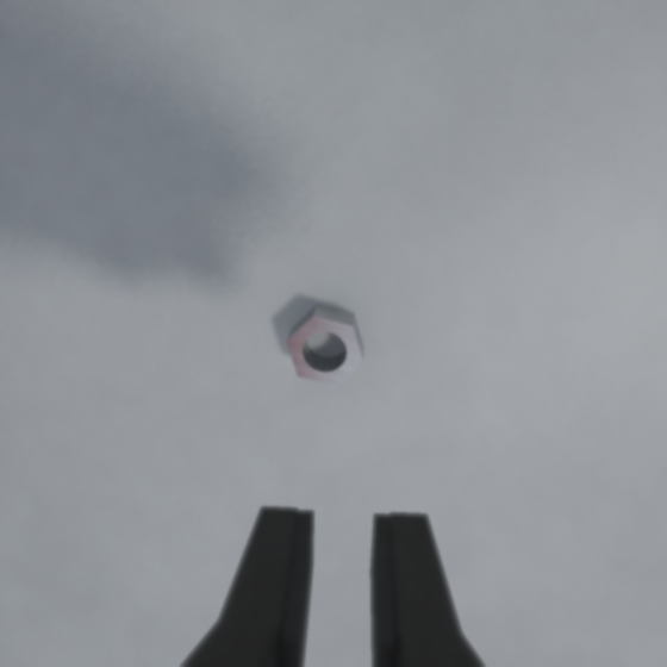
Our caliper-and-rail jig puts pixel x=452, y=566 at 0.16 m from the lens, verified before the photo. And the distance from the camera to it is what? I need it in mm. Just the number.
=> 160
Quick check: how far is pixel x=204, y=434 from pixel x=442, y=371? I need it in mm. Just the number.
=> 56
